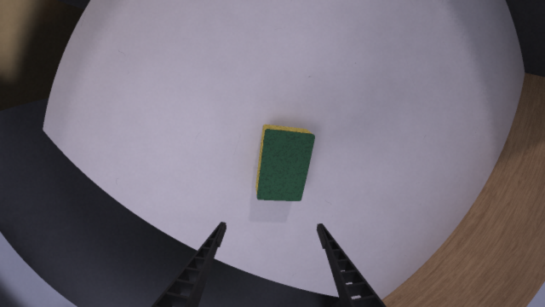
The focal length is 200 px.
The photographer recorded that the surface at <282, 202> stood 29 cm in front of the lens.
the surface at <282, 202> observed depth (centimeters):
29
